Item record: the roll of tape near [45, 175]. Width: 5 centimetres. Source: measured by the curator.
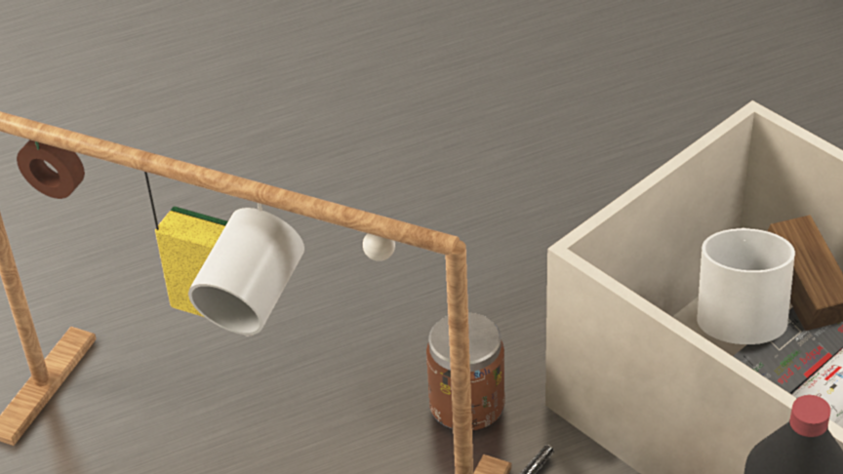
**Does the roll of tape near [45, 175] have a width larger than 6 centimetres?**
no

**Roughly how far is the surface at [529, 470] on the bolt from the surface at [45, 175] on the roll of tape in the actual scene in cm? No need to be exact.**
43

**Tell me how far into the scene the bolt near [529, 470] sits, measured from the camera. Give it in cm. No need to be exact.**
136

